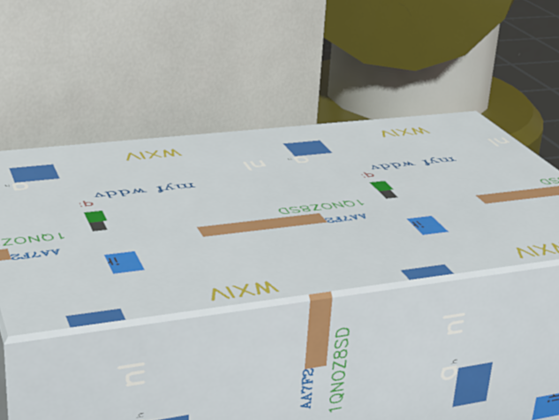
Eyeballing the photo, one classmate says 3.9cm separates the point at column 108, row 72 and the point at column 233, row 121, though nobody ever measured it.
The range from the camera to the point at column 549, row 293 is 20.7cm.
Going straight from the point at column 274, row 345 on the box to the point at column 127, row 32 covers 10cm.
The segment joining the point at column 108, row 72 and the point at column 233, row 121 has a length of 4.4cm.
